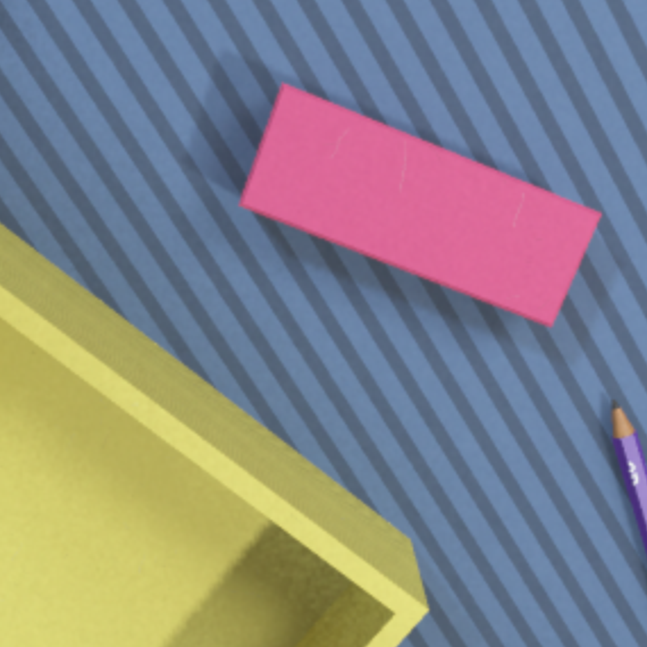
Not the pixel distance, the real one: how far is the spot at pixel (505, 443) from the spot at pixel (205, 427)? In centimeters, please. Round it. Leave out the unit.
11
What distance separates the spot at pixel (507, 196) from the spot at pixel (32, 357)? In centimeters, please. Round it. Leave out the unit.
17
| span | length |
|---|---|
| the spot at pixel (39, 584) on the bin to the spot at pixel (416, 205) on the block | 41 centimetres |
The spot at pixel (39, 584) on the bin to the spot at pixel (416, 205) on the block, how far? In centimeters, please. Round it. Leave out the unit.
41
